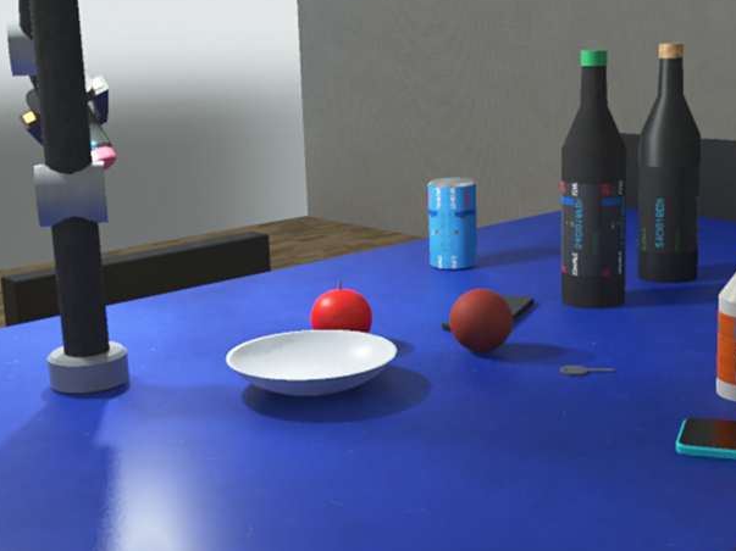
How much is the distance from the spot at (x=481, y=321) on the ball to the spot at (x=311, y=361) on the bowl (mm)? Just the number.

179

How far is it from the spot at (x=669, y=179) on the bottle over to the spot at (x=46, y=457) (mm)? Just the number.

854

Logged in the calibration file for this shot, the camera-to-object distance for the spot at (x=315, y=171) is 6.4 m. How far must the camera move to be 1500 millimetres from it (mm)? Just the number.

4900

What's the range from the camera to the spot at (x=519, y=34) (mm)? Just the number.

5091

